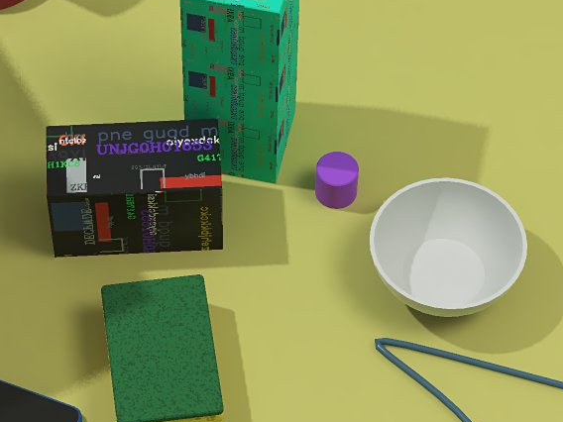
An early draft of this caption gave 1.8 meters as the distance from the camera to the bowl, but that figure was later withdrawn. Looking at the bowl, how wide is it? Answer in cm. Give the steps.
Depth ≈ 152.7 cm
Edge pixels: (370, 247), (526, 247)
Size in pixels = 526 - 370 = 156 px
Focal length ≈ 2130 px
True size = depth · size in pixels / focal length = 152.7 · 156 / 2130 = 11.2 cm
